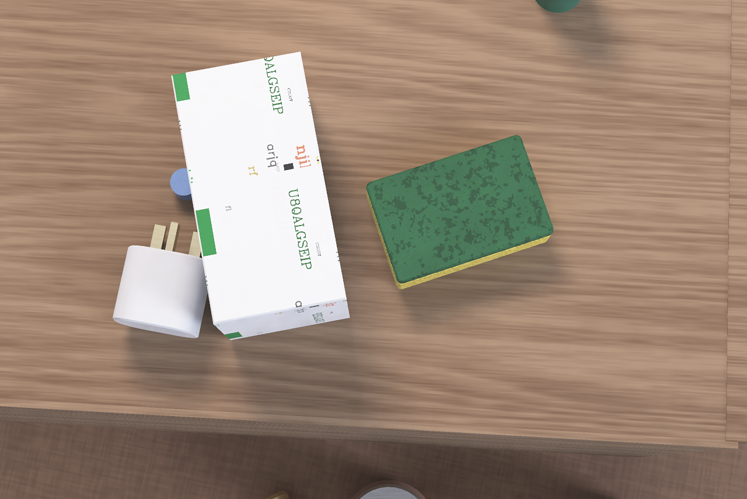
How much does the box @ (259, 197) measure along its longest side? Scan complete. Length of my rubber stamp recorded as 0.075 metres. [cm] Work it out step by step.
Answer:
Depth ≈ 72.2 cm
Edges: (234, 64), (283, 329)
Size in the image = √((283 - 234)² + (329 - 64)²) = 269 px
Focal length ≈ 1360 px
Real size = depth · size in the image / focal length = 72.2 · 269 / 1360 = 14.3 cm
